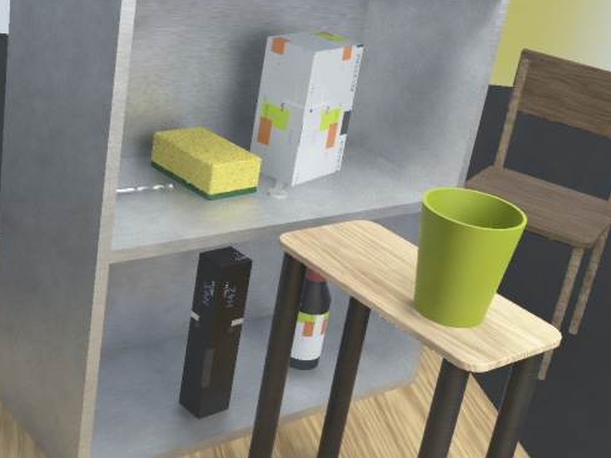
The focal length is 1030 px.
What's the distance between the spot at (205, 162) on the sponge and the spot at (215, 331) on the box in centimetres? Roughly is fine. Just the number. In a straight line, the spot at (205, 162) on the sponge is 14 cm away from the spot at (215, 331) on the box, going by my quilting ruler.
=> 14
